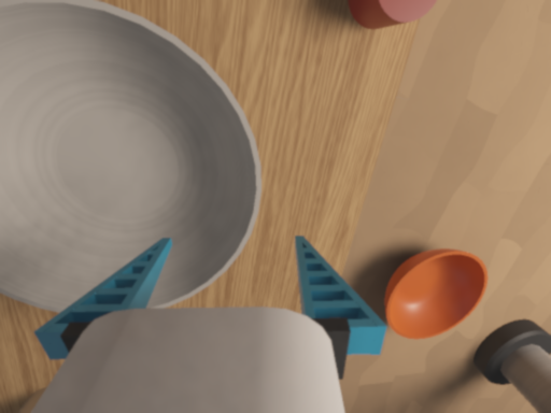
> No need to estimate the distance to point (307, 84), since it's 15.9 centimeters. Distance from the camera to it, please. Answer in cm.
15.9 centimeters
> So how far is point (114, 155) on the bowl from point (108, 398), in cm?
12.9 centimeters
